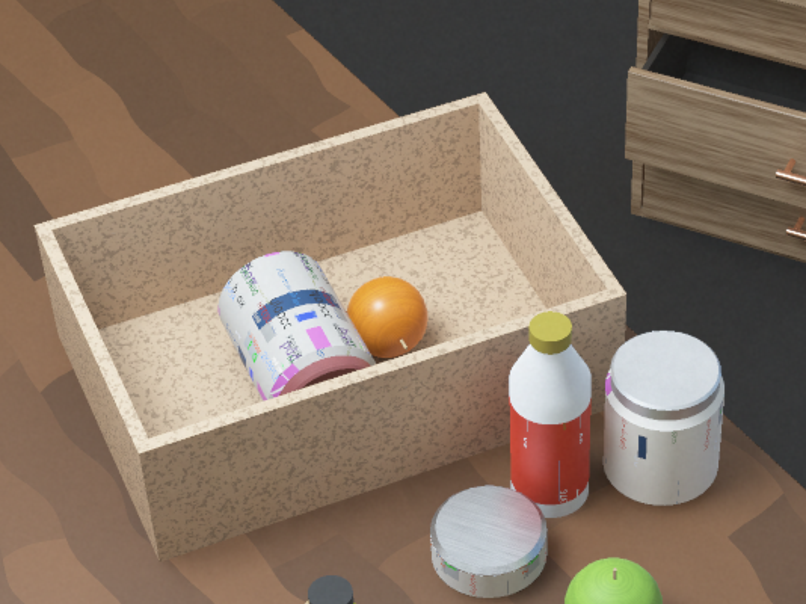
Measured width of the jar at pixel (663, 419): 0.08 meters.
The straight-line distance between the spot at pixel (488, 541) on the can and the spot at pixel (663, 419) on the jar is 0.15 meters.
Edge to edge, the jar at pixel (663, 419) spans 0.08 meters.
